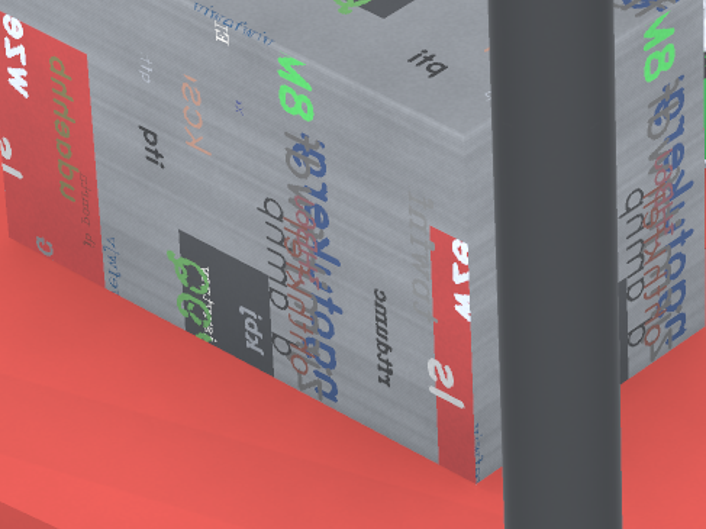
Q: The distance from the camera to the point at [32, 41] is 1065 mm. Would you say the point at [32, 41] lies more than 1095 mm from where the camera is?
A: No.
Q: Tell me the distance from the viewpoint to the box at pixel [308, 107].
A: 1016 mm.
